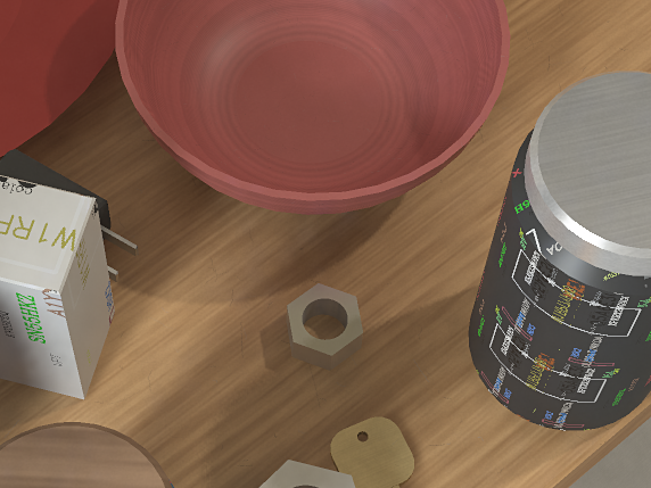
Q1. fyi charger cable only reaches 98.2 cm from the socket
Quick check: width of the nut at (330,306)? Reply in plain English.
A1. 2.7 cm or so.

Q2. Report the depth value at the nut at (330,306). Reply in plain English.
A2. Around 59.3 cm.

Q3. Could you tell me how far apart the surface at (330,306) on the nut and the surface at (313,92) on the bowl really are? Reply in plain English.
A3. I'd say 9.7 cm.

